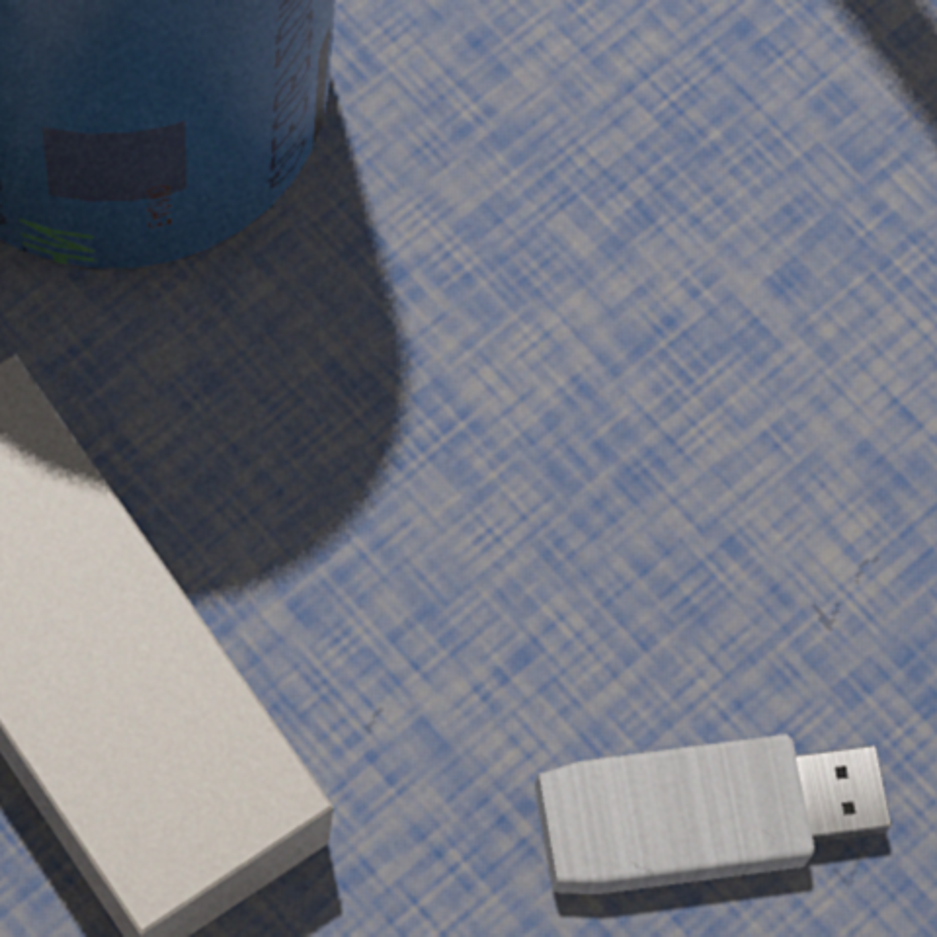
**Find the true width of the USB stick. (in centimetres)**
1.9cm

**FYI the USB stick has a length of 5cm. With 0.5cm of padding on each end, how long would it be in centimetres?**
6cm

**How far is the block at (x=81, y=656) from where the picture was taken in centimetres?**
46.9cm

